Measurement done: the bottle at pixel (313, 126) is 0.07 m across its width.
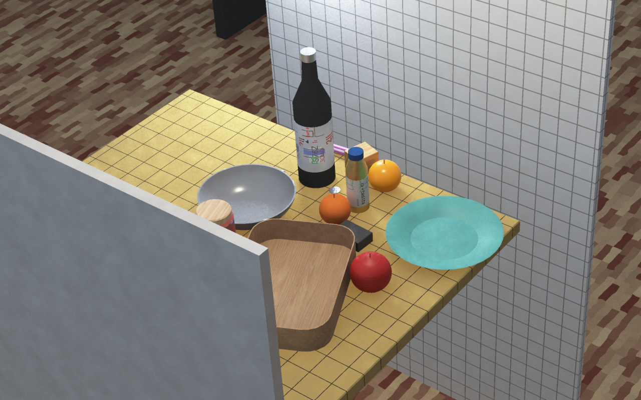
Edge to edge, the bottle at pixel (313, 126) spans 0.07 m.
